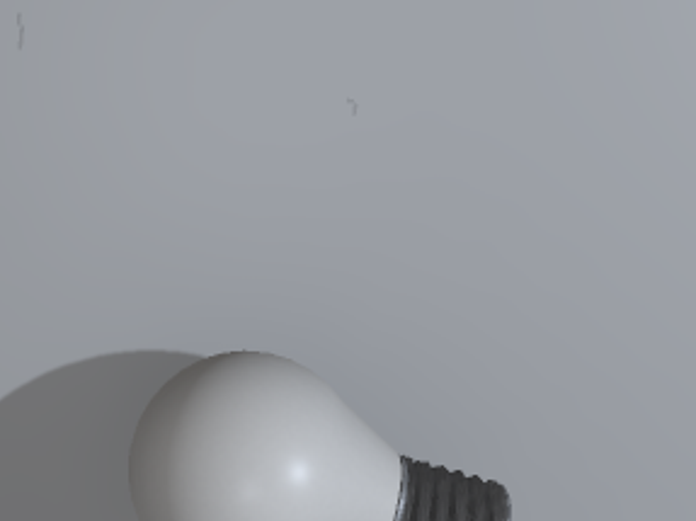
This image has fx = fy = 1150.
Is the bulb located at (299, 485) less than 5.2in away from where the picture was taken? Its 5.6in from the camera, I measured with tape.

No

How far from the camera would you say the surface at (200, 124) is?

Approx. 6.4in

